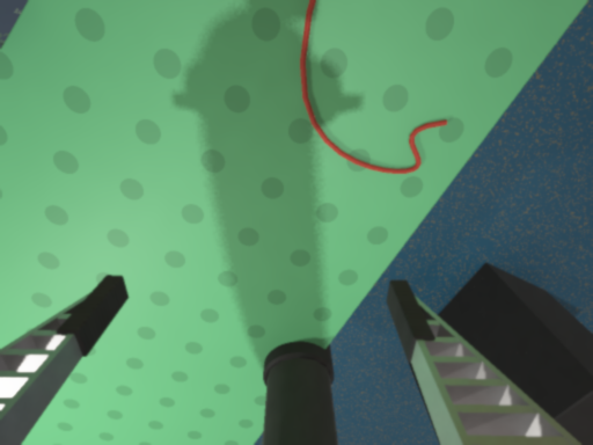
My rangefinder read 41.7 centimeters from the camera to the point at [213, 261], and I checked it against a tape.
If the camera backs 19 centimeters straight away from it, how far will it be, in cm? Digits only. 60.7
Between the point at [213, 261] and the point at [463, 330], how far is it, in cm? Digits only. 145.9
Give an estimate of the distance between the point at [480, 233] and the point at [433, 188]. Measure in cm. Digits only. 128.3
